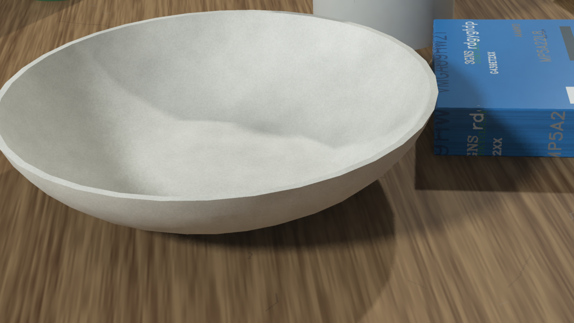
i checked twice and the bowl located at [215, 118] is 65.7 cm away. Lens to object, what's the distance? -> 65.7 cm
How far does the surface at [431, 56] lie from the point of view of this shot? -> About 74.6 cm
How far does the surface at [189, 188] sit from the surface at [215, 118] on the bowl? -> About 8.9 cm
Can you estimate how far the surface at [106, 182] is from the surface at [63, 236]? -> About 5 cm
